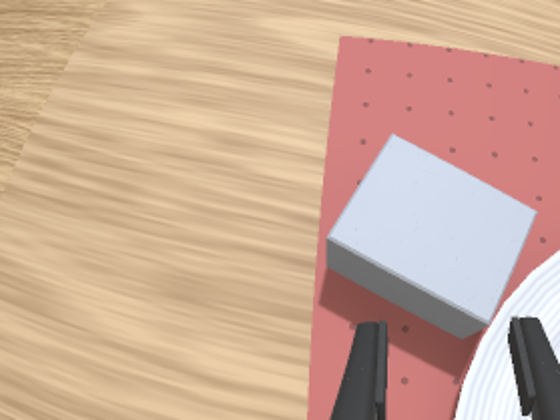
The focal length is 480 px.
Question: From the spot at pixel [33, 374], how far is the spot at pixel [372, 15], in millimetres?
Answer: 302

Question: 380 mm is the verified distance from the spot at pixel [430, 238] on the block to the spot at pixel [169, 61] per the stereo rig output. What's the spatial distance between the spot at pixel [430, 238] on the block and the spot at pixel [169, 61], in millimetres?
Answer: 380

